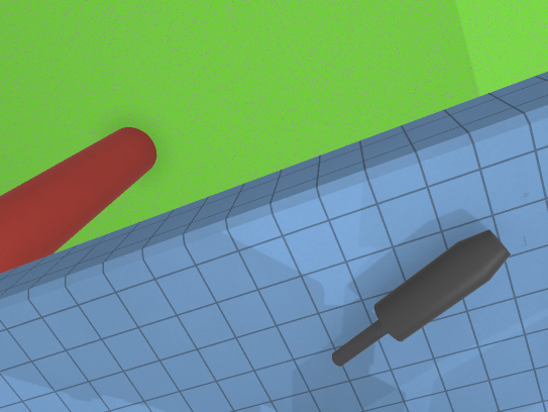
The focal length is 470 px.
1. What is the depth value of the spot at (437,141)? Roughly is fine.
Roughly 10 centimeters
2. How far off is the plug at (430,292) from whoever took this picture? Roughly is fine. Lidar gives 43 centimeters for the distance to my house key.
Roughly 10 centimeters
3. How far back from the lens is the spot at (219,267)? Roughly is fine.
Roughly 12 centimeters
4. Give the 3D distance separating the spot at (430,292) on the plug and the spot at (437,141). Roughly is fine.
Roughly 3 centimeters
